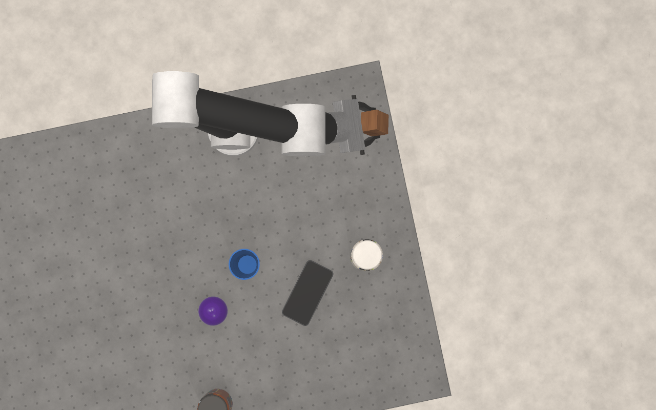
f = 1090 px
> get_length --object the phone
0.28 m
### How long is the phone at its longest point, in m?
0.28

